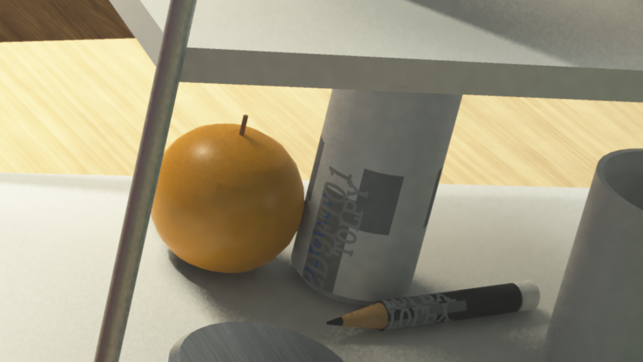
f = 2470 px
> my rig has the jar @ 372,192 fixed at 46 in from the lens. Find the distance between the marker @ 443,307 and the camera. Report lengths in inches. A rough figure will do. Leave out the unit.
47
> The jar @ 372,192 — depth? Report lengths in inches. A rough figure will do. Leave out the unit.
46
